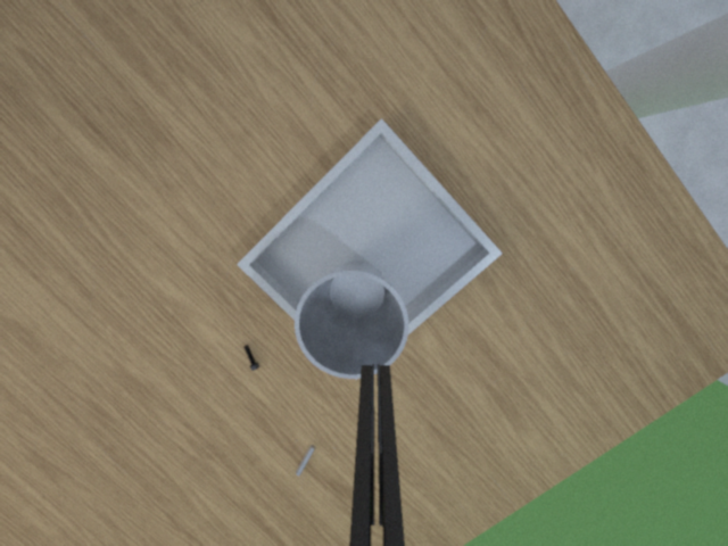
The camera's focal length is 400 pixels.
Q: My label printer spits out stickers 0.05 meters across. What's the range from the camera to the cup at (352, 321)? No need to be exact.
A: The camera is separated from the cup at (352, 321) by 0.35 meters.
